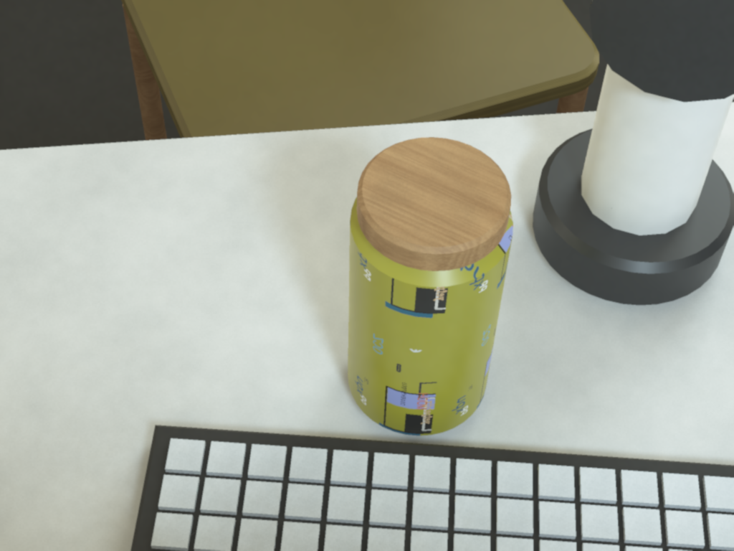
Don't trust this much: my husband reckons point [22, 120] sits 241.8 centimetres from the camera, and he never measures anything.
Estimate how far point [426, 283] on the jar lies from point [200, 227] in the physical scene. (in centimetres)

21.3 centimetres

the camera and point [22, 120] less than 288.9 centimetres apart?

Yes

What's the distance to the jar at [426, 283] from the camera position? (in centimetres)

51.7 centimetres

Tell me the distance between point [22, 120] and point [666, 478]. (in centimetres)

148.3 centimetres

